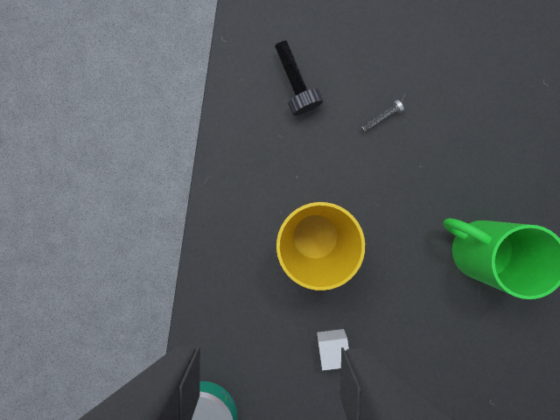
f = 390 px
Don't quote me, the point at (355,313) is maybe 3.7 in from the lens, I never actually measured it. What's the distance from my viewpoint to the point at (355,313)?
18.9 in.
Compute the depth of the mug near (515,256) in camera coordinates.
18 in.
